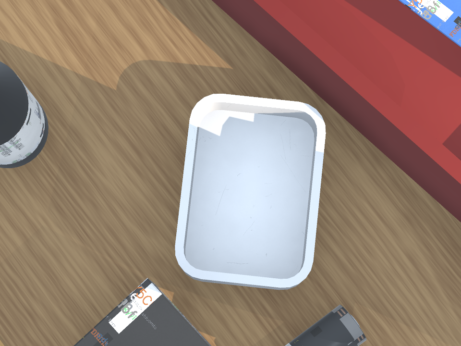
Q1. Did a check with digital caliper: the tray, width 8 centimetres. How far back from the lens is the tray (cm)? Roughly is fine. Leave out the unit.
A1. 69

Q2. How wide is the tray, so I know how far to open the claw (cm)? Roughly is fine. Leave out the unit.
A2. 8

